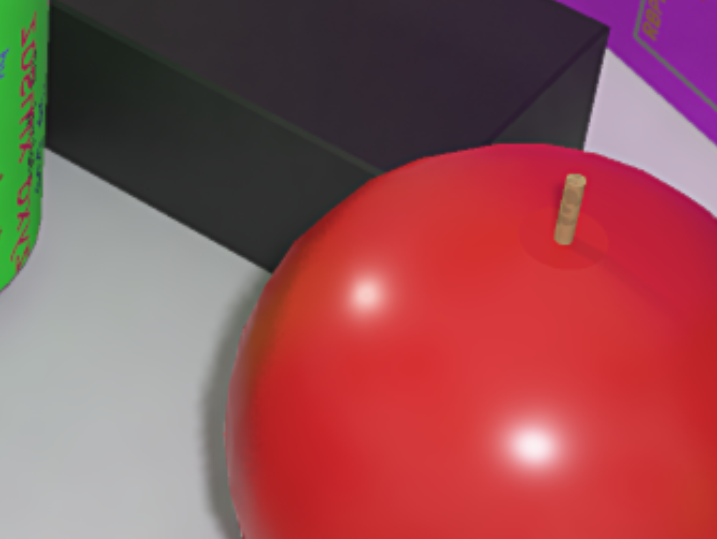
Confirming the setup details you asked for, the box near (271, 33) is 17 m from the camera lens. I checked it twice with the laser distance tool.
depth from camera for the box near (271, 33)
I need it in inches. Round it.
I think there's been a mix-up: it looks like 17 inches, not 17 m.

